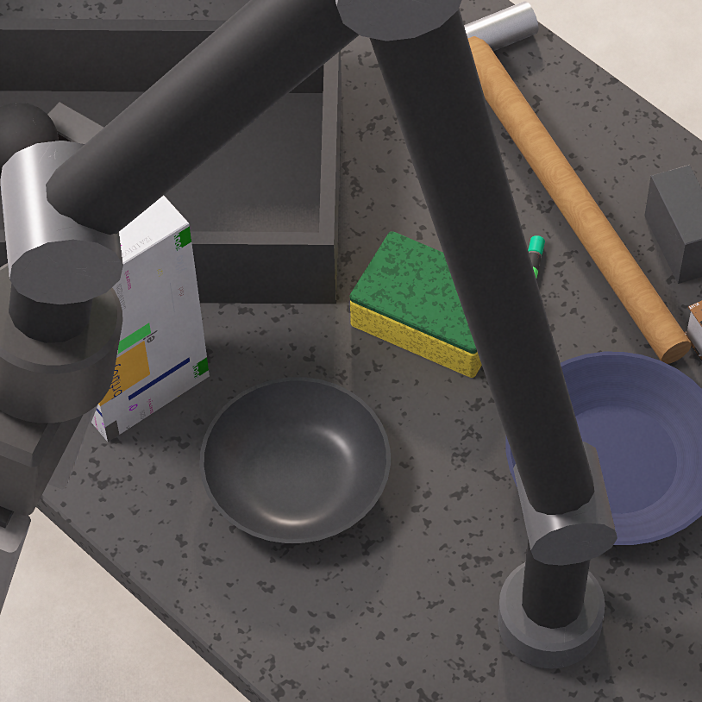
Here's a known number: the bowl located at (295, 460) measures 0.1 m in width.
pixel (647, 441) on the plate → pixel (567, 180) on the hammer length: 0.17 m
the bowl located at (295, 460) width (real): 0.1 m
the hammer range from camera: 1.34 m
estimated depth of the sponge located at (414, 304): 1.28 m
